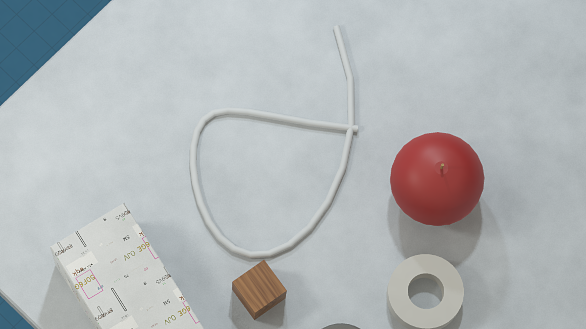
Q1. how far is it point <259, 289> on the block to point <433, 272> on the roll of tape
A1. Somewhere around 0.15 m.

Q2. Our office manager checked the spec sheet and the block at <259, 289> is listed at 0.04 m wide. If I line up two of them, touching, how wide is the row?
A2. It works out to 0.08 m.

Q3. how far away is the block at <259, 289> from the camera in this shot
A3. Depth: 2.05 m.

